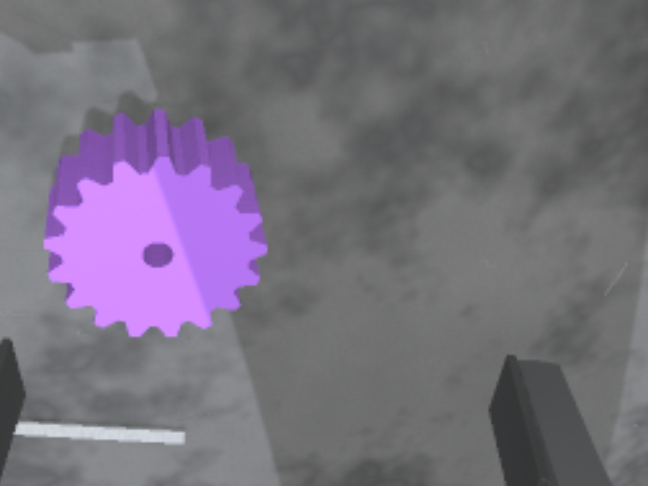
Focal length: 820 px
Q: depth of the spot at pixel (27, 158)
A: 168 millimeters
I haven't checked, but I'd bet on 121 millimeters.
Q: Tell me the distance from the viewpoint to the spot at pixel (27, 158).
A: 168 millimeters
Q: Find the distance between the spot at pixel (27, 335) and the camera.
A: 194 millimeters
